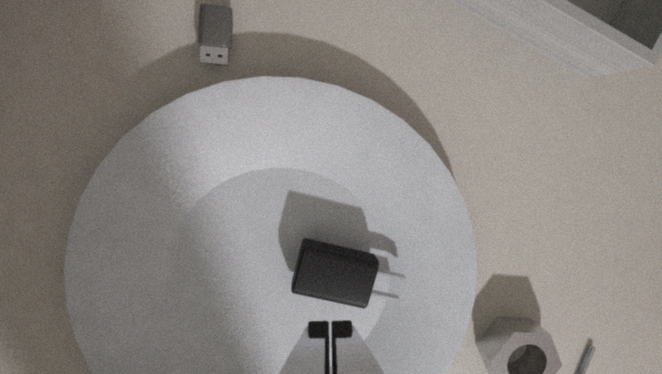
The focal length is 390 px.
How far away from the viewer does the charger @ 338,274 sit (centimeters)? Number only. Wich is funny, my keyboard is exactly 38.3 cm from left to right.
20.9

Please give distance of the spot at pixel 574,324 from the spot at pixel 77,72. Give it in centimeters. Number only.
32.9

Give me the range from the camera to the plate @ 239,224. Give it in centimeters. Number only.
22.1

